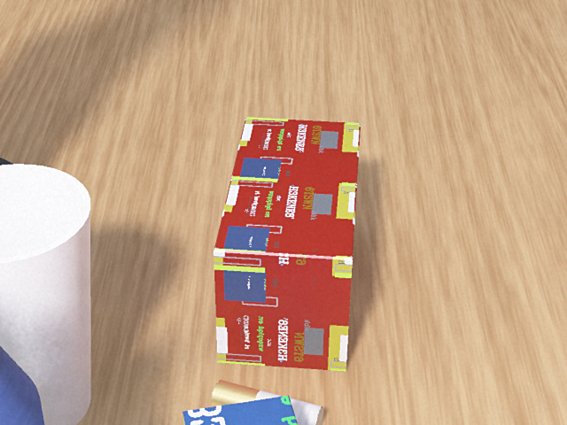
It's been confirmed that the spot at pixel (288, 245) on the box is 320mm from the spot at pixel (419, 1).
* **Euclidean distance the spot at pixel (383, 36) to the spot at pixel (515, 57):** 73mm
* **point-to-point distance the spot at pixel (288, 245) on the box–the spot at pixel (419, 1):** 320mm
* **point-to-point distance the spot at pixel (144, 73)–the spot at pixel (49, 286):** 262mm
